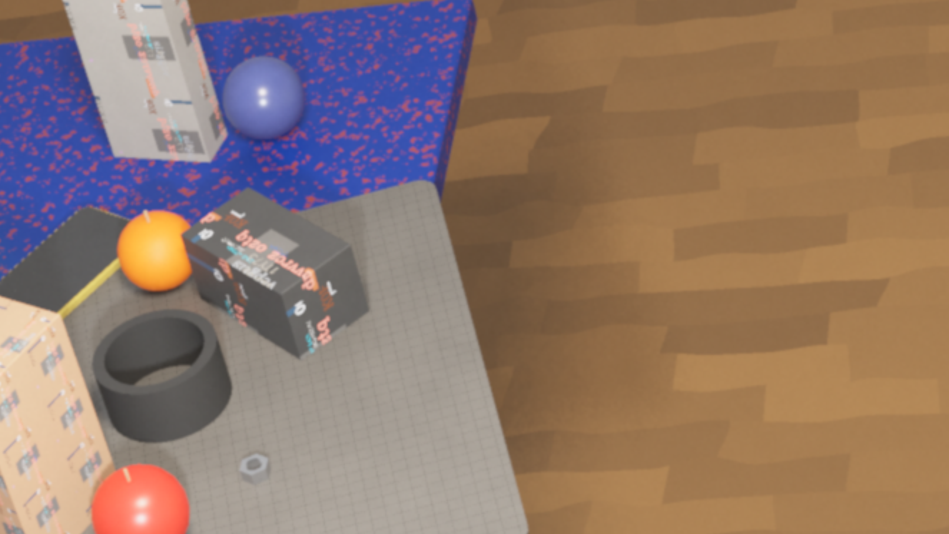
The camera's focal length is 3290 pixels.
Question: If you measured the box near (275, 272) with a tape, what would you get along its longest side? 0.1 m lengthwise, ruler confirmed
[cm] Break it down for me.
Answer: Real span = 10.0 cm (from the question)
Answer: 10.0 cm
